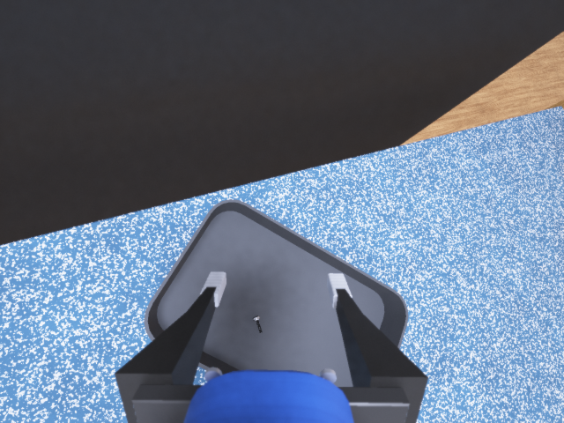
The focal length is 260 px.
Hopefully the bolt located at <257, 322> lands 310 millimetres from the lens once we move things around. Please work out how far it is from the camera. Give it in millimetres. approx. 345 millimetres
